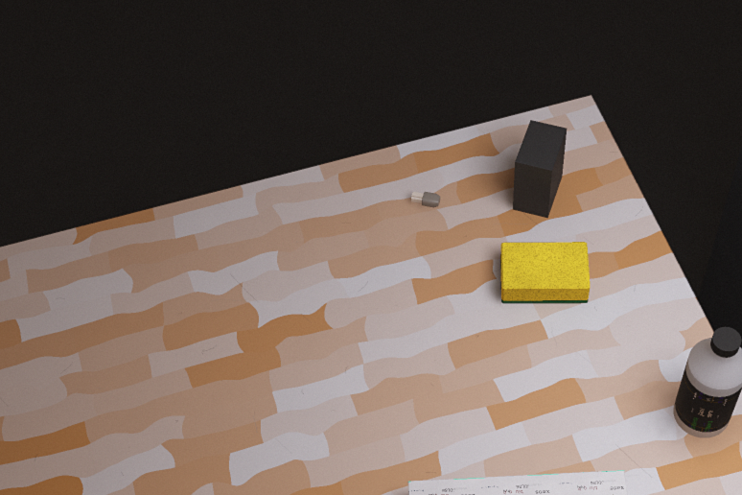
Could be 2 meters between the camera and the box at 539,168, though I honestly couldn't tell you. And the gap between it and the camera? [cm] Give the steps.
Real size ~ 11.9 cm
Edges: (528, 213), (548, 123)
Apparent size = sqrt((548 - 528)**2 + (213 - 123)**2) = 92 px
Focal length ~ 1200 px
Distance from the camera = focal length * real size / apparent size = 1200 * 11.9 / 92 = 155.2 cm
